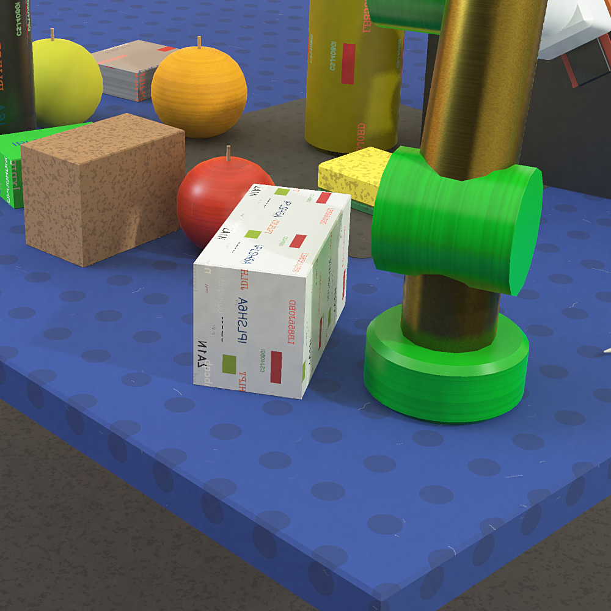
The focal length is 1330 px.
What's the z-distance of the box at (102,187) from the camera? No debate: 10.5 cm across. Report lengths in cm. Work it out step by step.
Physical span: about 10.5 cm (your figure)
Opposite edges: (23, 195), (179, 185)
Span in pixels = sqrt((179 - 23)^2 + (195 - 185)^2) = 156 px
Distance from the camera = focal length * physical span / span in pixels = 1330 * 10.5 / 156 = 89.5 cm
